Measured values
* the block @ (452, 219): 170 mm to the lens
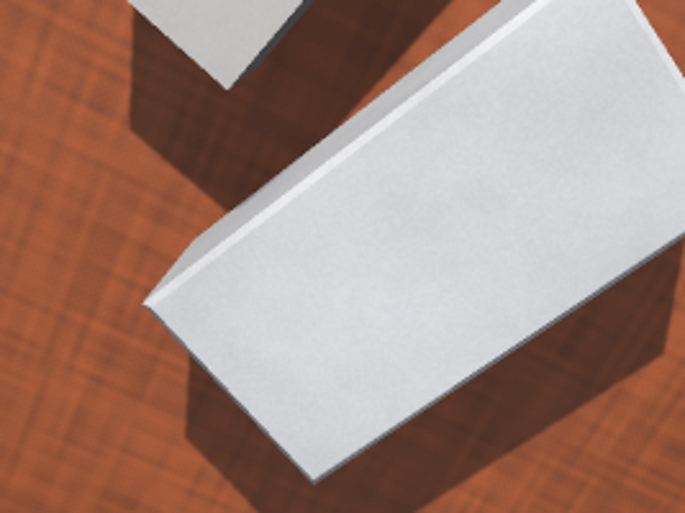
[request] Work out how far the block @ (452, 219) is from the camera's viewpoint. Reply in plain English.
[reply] 170 mm, going by the figure you gave.
